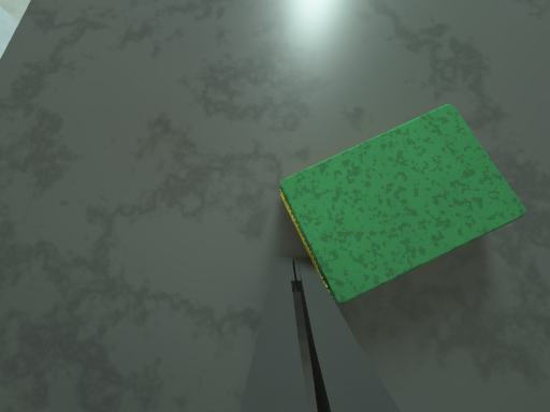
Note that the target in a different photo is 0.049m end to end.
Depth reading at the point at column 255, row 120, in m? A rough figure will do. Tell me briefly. 0.15m or so.
